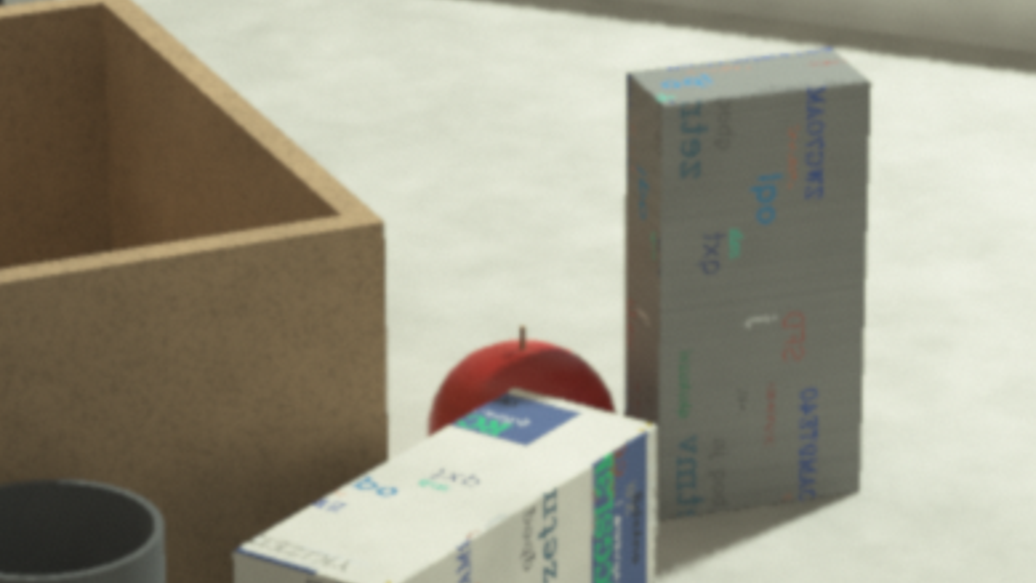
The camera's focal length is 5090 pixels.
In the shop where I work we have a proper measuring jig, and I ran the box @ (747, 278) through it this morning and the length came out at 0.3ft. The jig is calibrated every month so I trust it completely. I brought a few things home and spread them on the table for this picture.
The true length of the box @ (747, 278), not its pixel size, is 0.3ft.
